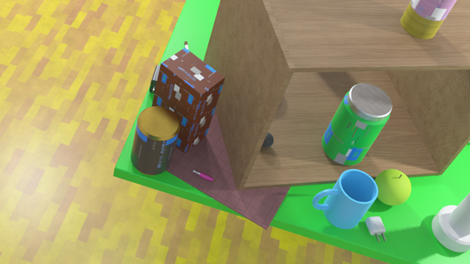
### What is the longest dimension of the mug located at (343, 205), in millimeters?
109 mm

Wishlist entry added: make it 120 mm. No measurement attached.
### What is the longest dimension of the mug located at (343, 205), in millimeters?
109 mm

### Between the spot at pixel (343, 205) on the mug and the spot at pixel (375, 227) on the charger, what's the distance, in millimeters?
88 mm

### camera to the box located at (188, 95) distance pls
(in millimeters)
1060 mm

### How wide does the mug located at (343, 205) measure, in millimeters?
69 mm

